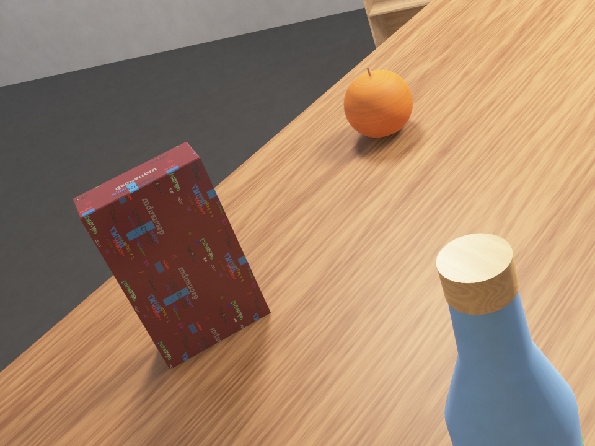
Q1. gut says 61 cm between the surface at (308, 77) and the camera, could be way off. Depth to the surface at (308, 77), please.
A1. 307.3 cm.

